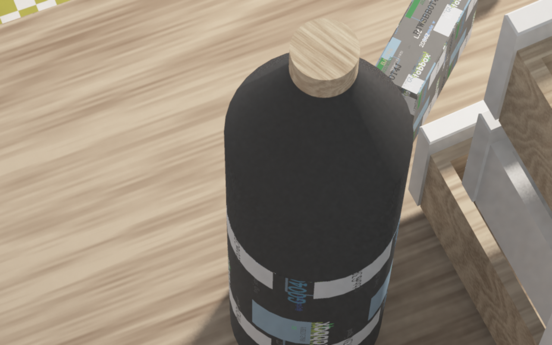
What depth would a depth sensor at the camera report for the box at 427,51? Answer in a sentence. I'd estimate 105.2cm.
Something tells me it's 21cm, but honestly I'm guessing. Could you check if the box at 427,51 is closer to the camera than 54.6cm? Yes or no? no
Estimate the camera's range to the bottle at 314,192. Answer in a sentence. It's 82.4cm away.
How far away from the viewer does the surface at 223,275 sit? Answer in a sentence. I'd estimate 107.1cm.
